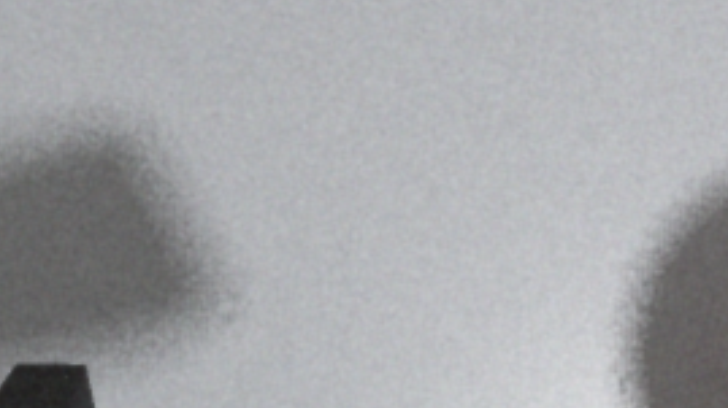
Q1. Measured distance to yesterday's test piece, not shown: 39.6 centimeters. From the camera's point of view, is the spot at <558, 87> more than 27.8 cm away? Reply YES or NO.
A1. NO

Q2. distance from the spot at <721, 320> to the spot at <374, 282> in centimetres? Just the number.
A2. 7.3

